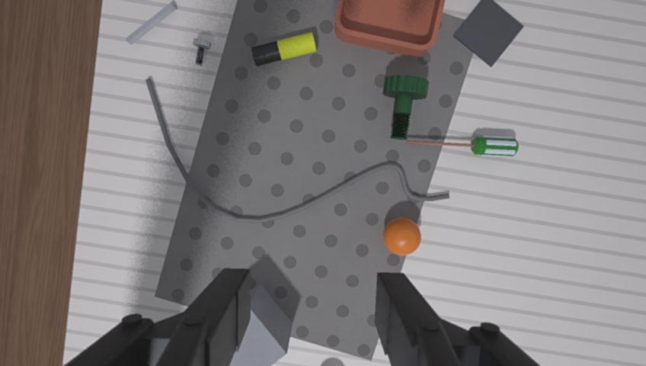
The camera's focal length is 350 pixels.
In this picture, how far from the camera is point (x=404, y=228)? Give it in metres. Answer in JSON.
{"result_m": 0.38}

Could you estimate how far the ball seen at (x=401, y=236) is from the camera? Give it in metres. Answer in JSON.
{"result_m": 0.38}

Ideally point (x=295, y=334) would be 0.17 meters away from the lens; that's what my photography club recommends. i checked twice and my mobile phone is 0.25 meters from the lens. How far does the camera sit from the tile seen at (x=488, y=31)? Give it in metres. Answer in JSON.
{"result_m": 0.4}

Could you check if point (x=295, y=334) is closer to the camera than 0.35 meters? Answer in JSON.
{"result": false}

